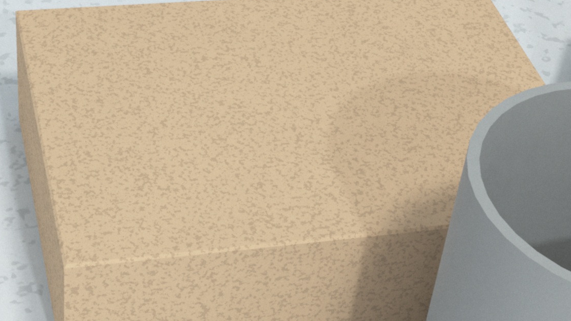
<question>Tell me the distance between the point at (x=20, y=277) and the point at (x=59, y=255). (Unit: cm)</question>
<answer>About 5.5 cm.</answer>
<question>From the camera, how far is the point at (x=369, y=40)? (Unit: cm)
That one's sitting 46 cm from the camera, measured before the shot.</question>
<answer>46 cm.</answer>
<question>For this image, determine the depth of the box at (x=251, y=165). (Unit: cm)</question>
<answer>About 40.3 cm.</answer>
